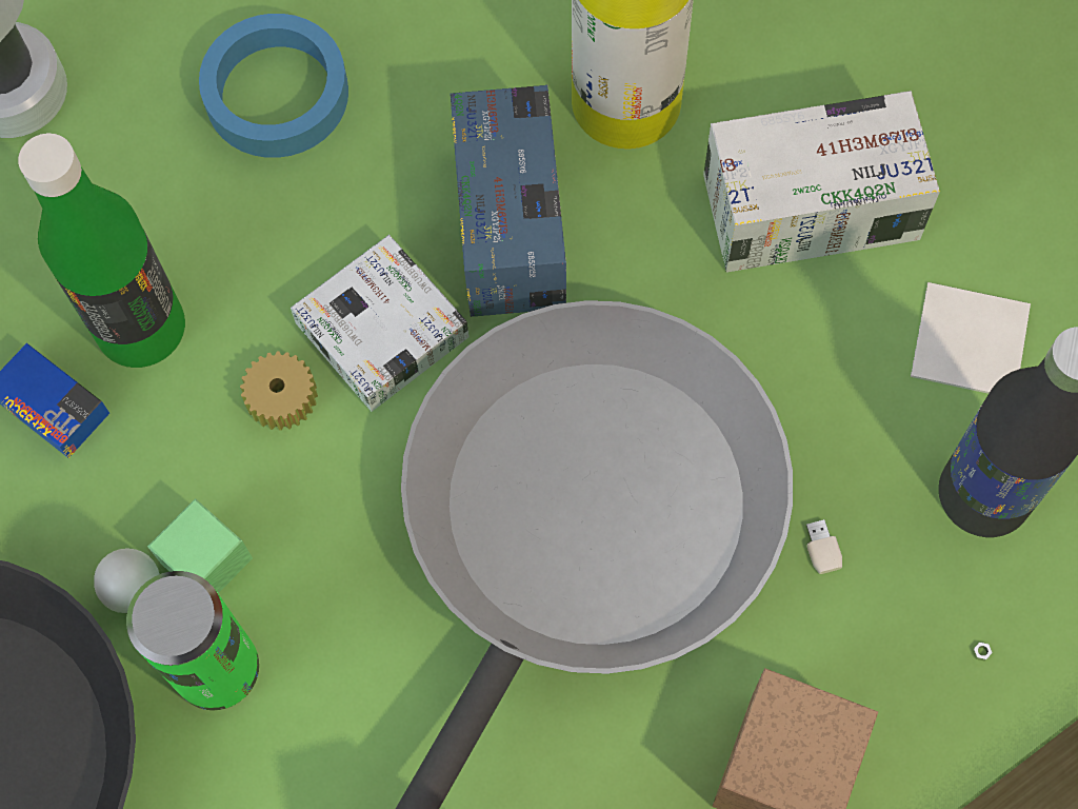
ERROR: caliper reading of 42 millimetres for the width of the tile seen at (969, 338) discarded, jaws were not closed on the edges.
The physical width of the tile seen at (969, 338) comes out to 68 millimetres.
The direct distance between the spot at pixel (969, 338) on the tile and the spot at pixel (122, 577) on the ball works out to 560 millimetres.
